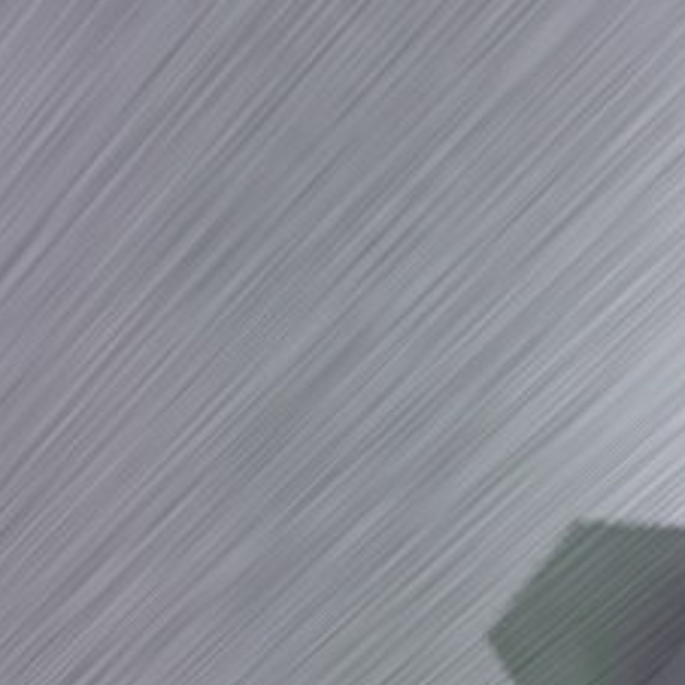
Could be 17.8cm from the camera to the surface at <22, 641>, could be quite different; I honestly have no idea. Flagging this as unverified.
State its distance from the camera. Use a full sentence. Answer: In camera coordinates, the surface at <22, 641> has a depth of 20.8cm.
